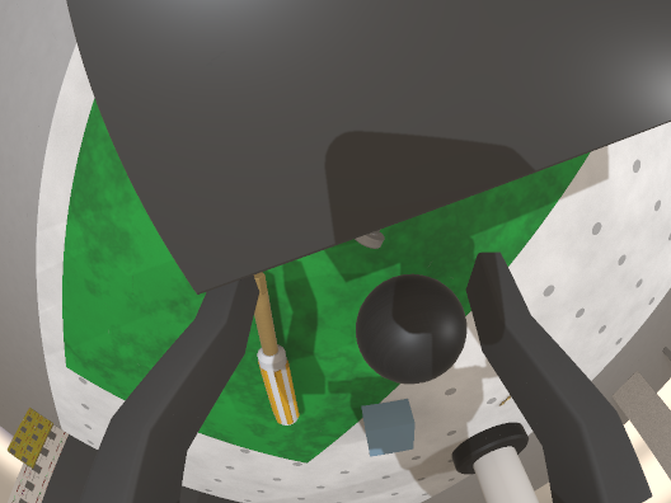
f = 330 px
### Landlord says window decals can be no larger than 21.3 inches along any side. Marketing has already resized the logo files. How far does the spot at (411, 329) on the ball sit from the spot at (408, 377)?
1 inch

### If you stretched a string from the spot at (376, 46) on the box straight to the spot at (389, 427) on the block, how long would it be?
9.4 inches

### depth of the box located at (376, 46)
1.5 inches

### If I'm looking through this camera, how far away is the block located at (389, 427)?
8.5 inches

